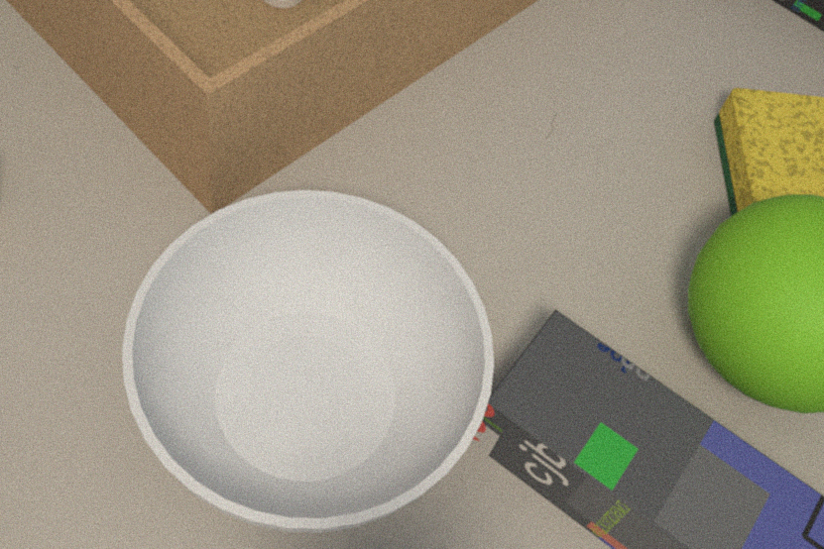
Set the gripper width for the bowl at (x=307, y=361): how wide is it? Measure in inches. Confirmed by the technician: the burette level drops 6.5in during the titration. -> Roughly 5in.
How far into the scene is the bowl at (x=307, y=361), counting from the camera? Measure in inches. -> Roughly 15in.
